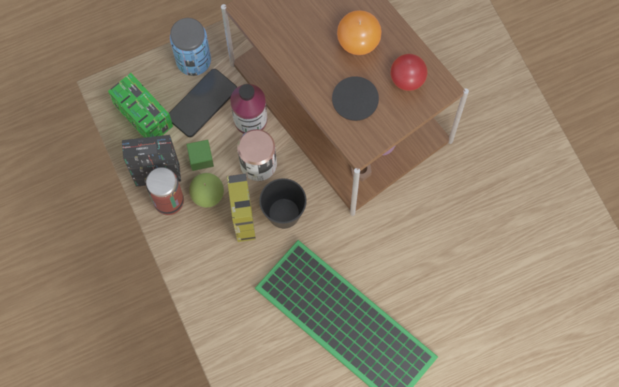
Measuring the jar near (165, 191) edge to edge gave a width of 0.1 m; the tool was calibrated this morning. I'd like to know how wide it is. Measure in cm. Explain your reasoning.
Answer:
Actual size ≈ 10.0 cm, as given
No estimate is needed, so the answer is 10.0 cm.
